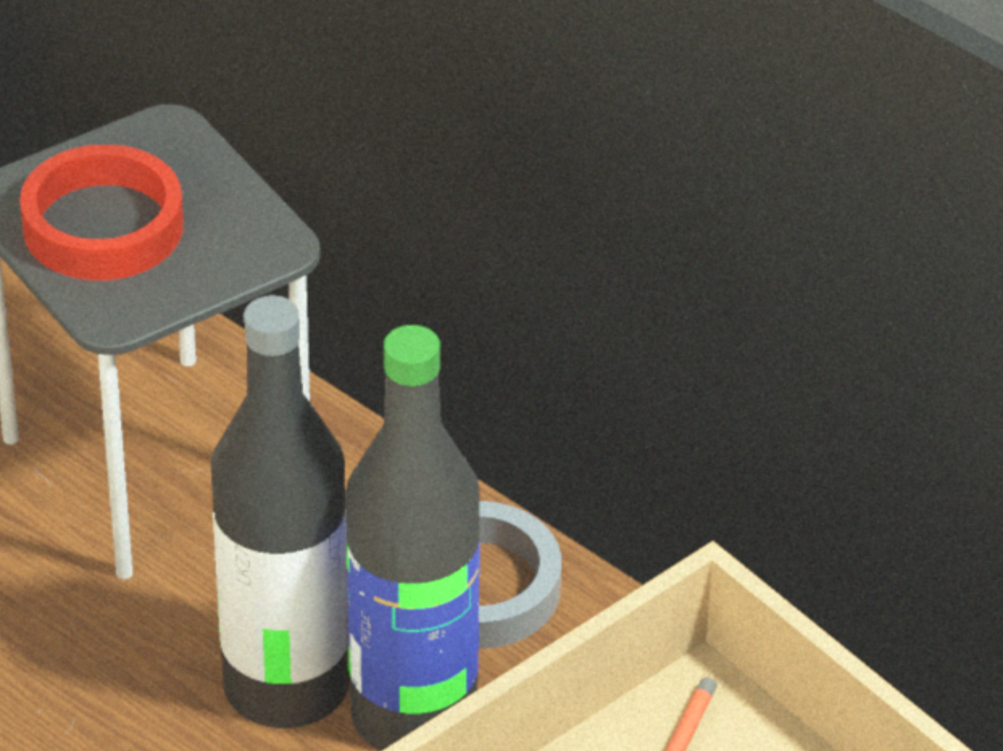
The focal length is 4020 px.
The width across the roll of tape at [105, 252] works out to 0.09 m.
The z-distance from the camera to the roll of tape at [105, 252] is 2.34 m.
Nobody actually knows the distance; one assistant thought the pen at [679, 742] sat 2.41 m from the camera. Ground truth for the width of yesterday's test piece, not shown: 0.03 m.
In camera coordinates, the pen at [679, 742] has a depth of 2.38 m.
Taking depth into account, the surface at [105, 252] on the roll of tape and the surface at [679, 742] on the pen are 0.44 m apart.
